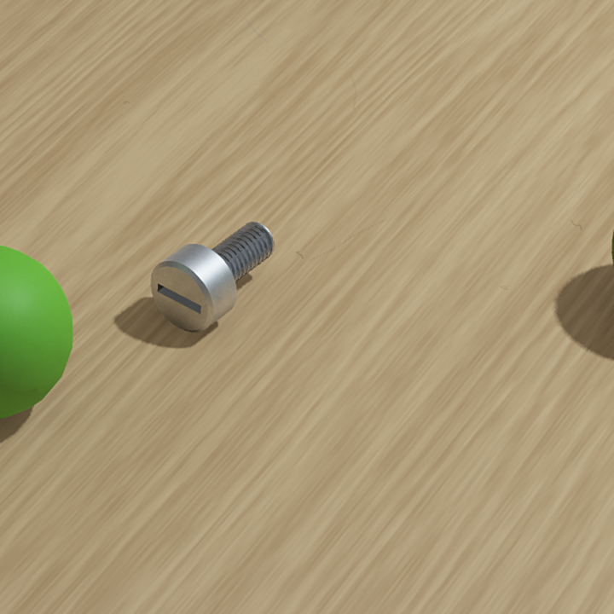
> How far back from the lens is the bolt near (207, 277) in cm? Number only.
100.8
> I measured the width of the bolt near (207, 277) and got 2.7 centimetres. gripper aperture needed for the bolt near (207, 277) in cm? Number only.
2.7
